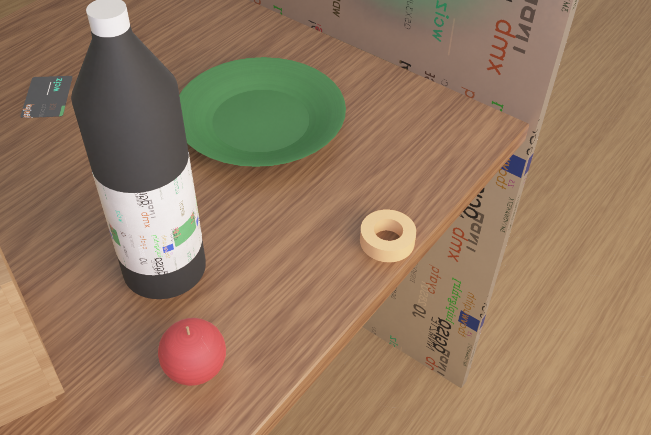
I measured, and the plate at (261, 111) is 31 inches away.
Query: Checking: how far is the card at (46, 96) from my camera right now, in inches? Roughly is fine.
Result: 32 inches.
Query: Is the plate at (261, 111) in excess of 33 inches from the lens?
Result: No.
